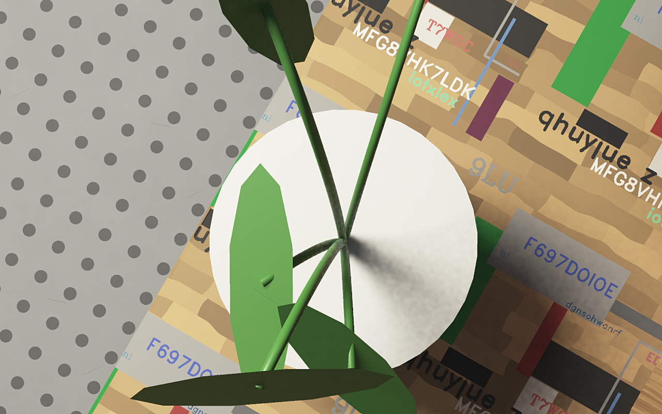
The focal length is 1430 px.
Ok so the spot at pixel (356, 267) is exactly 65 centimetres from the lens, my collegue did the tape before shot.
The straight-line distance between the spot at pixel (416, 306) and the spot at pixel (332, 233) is 5 centimetres.
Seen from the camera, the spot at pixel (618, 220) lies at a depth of 76.1 centimetres.
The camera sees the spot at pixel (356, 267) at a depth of 65 centimetres.
